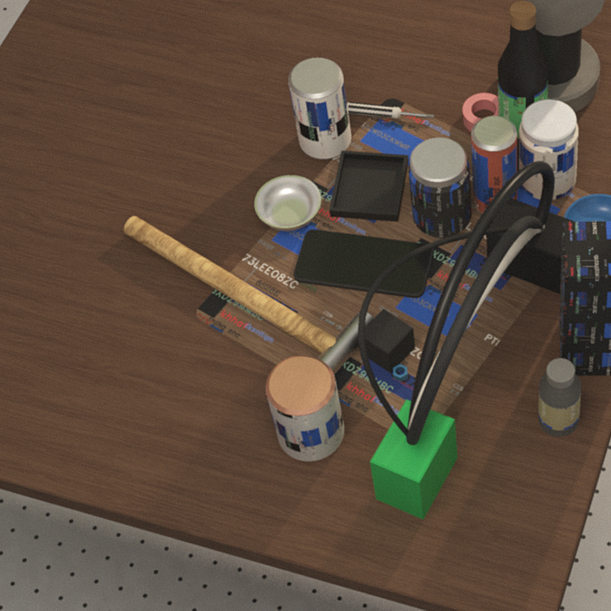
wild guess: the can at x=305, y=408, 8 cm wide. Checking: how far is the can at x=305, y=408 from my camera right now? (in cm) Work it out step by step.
Physical span ≈ 7.1 cm
Opposite edges: (273, 416), (338, 400)
Span in the image = √((338 − 273)² + (416 − 400)²) = 67 px
Focal length ≈ 1570 px
Depth = focal length × physical span ÷ span in the image = 1570 × 7.1 ÷ 67 = 166.4 cm
